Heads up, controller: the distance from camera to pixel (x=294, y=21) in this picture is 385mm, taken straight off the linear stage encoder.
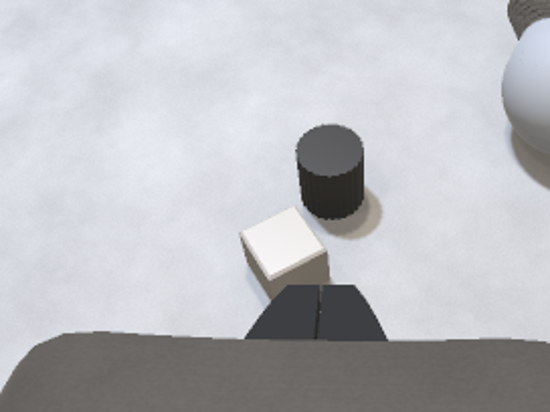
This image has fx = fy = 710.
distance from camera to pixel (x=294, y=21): 385mm.
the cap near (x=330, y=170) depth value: 282mm.
